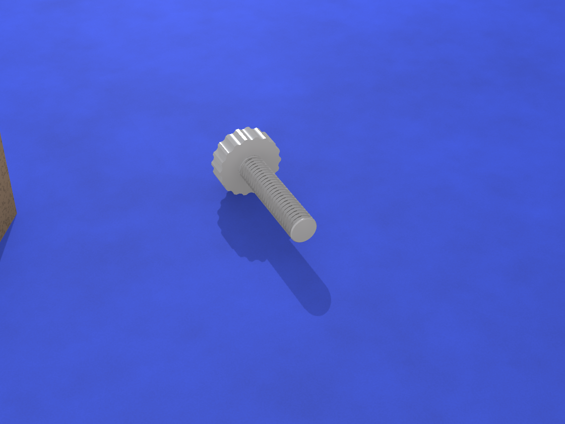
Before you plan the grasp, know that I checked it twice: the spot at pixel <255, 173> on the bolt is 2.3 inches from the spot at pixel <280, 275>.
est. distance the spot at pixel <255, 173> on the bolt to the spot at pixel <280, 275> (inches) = 2.3
